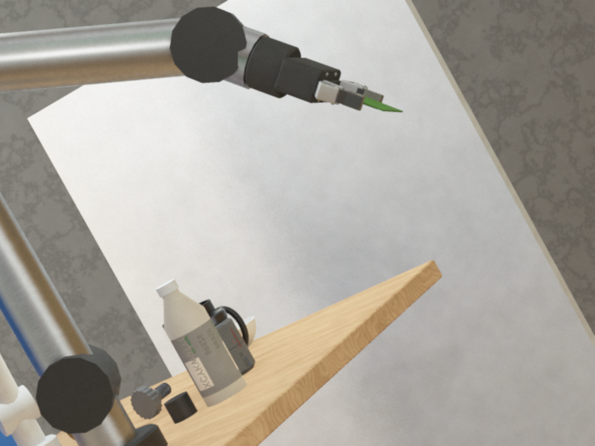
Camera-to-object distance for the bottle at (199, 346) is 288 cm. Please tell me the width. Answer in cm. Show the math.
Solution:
Distance = 288.0 cm (your figure)
Edge pixels: (177, 351), (216, 329)
Size in the image = √((216 − 177)² + (351 − 329)²) = 45 px
Focal length ≈ 1940 px
Actual size = distance × size in the image / focal length = 288.0 × 45 / 1940 = 6.7 cm
